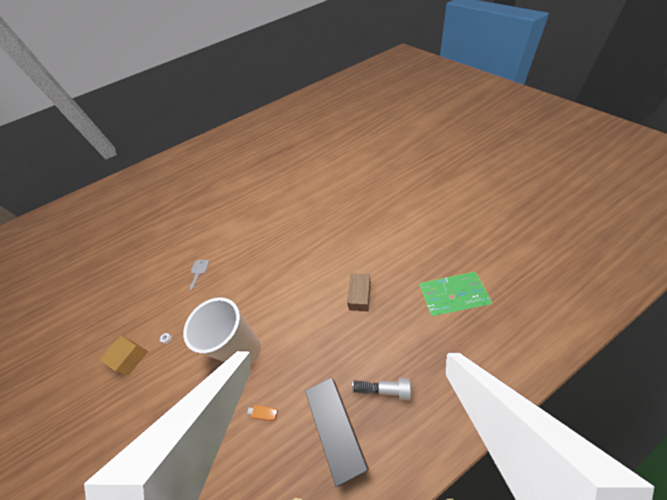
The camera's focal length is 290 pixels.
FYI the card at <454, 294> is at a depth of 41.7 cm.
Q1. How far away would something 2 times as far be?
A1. 83.4 cm

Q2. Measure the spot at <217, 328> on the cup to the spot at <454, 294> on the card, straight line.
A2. about 33.4 cm

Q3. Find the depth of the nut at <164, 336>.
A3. about 44.6 cm

